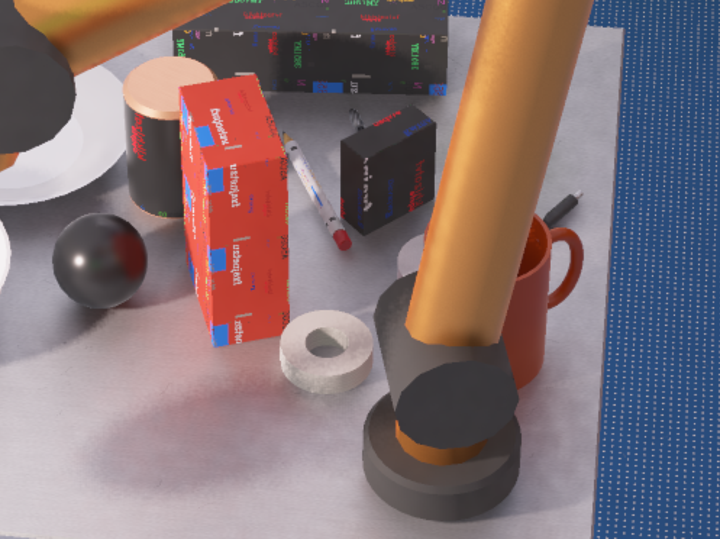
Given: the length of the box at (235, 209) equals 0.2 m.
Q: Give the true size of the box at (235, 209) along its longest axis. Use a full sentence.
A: The longest visible dimension of the box at (235, 209) is 0.2 m.
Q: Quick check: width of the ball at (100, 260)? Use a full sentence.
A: The physical width of the ball at (100, 260) comes out to 0.07 m.
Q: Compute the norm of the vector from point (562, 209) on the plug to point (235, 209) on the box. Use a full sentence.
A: The distance from point (562, 209) on the plug to point (235, 209) on the box is 0.31 m.
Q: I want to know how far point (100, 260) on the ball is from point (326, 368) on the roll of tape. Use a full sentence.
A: Measured point to point, point (100, 260) on the ball and point (326, 368) on the roll of tape are 0.19 m apart.
